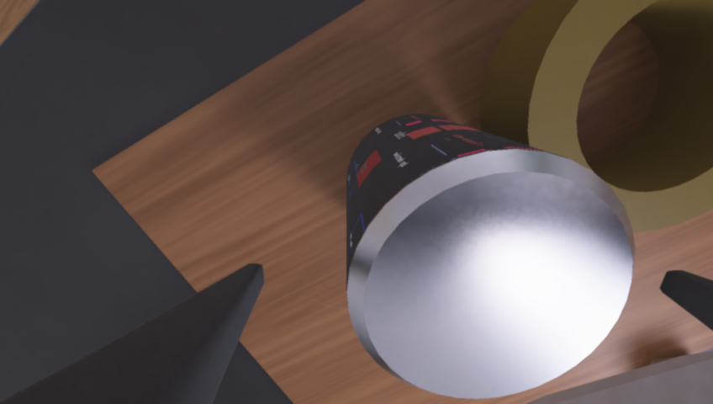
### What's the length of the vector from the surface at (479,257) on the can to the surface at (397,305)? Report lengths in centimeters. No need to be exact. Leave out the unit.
2

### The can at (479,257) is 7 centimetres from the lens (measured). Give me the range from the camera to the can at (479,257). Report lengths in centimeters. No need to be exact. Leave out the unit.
7

